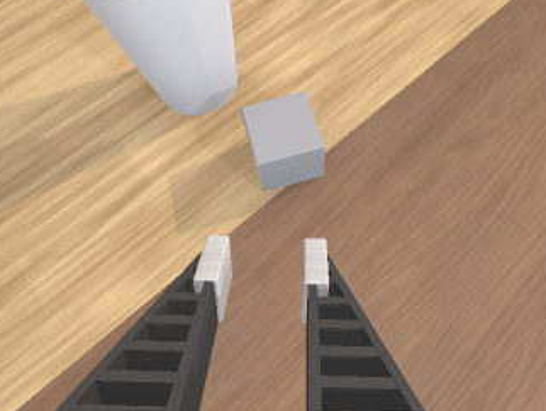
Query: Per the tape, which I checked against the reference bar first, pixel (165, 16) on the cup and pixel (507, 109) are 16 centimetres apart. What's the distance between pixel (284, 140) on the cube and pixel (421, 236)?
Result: About 7 centimetres.
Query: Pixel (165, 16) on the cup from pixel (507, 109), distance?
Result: 16 centimetres.
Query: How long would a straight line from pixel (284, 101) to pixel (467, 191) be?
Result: About 9 centimetres.
